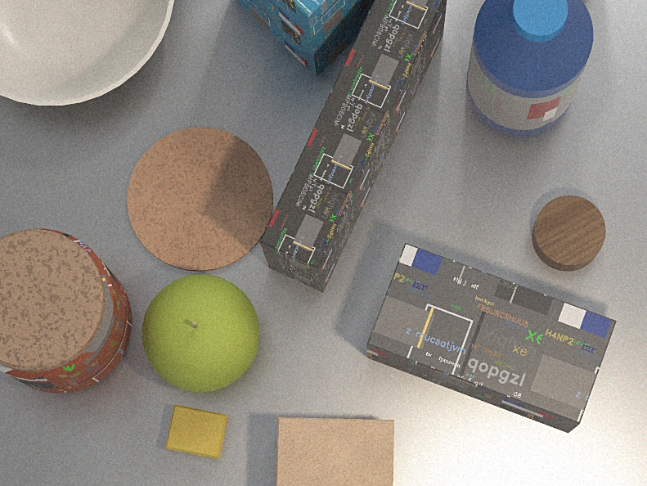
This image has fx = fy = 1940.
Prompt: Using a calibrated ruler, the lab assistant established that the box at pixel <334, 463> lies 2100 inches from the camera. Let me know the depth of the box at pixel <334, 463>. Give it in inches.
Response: 2100 inches can't be right. It looks like about 44 inches.

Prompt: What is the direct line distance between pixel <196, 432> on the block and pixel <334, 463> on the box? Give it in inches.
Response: roughly 4 inches

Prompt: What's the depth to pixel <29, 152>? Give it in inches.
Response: roughly 48 inches

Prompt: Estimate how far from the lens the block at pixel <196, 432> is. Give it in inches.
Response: roughly 46 inches

